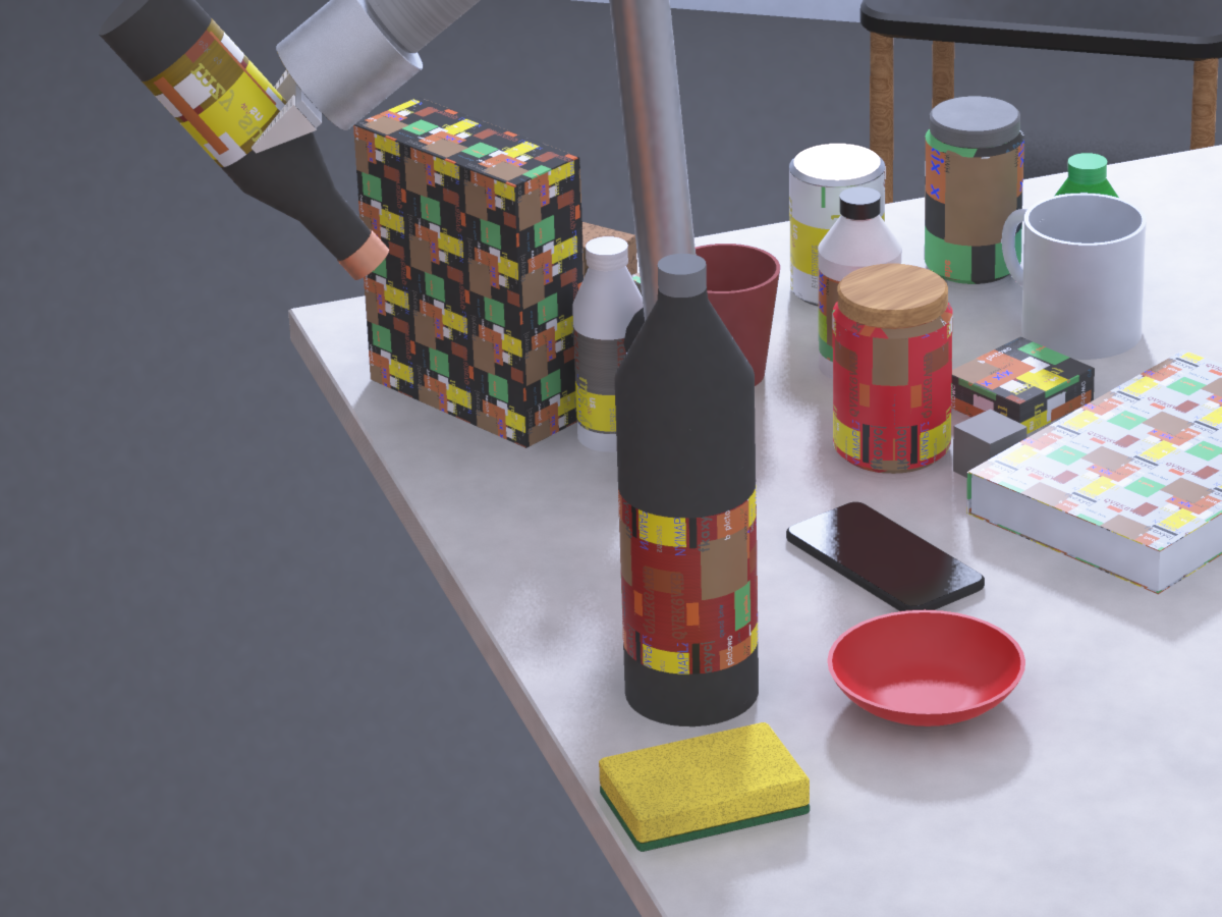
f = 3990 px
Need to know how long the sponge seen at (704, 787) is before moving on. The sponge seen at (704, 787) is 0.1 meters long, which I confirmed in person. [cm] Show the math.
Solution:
Physical size: about 10.0 cm (from the question)
So the length is 10.0 cm.
